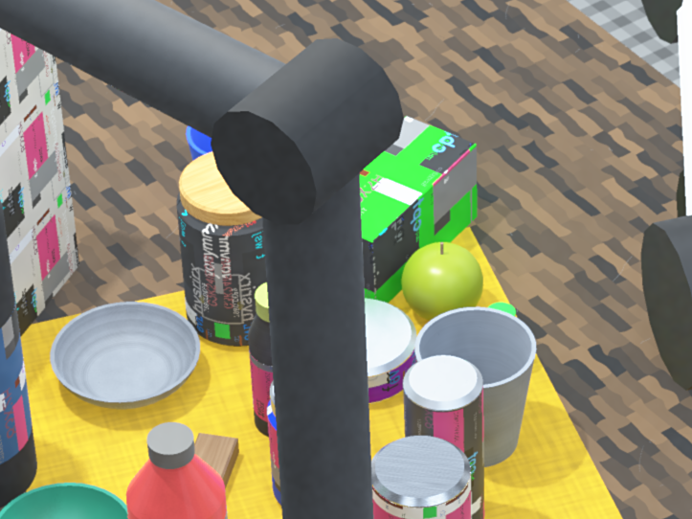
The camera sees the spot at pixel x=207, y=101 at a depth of 152 cm.
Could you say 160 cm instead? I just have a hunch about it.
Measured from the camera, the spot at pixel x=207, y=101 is 152 cm away.
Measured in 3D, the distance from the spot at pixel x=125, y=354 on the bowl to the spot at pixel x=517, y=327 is 30 cm.
